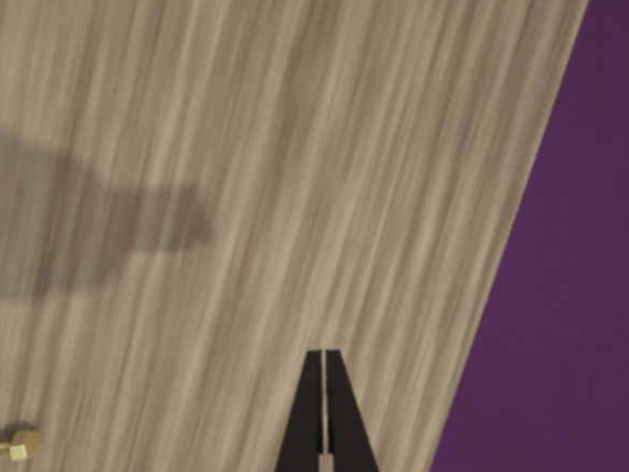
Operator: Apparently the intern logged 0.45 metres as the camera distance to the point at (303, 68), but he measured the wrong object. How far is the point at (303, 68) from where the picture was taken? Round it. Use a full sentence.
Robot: The z-distance from the camera to the point at (303, 68) is 0.19 metres.
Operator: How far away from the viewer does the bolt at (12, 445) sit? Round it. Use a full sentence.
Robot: The camera sees the bolt at (12, 445) at a depth of 0.19 metres.
